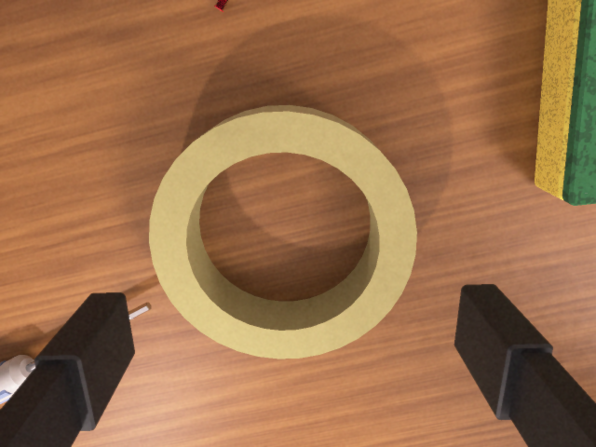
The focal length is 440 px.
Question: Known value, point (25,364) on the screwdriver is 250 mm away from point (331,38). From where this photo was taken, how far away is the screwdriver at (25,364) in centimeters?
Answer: 25.8

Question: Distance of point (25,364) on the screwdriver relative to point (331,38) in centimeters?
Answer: 25

